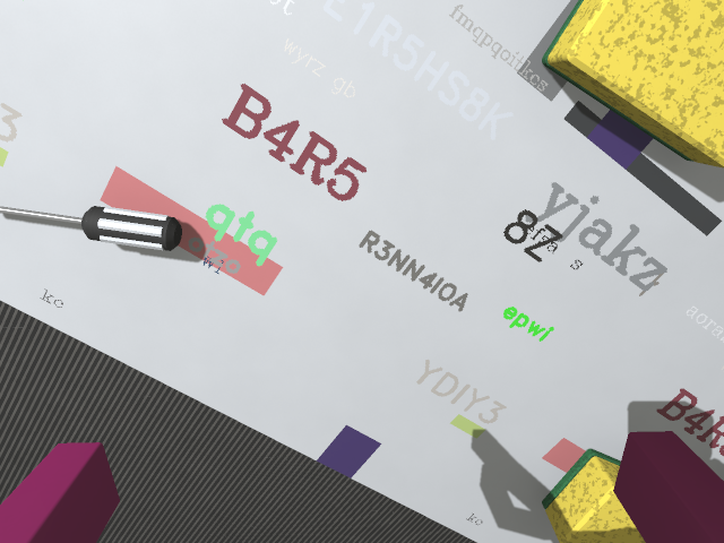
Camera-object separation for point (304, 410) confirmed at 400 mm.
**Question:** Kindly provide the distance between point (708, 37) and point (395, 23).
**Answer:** about 179 mm

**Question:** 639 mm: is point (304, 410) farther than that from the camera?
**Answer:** no

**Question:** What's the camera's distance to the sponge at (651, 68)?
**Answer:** about 259 mm

